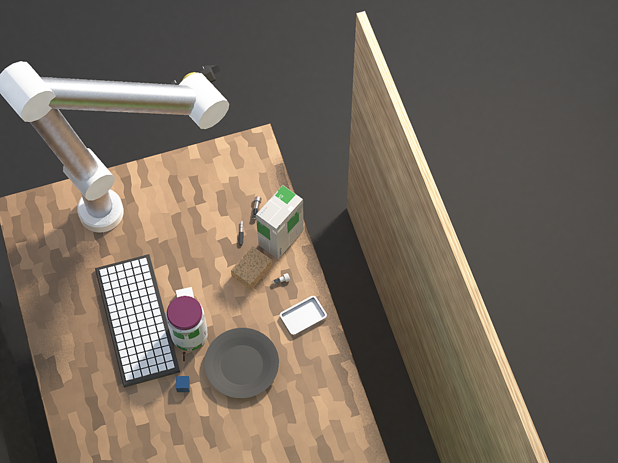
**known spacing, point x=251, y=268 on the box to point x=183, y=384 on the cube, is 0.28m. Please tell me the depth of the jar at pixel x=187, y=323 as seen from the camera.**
2.51m

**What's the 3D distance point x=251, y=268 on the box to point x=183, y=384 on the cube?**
0.28m

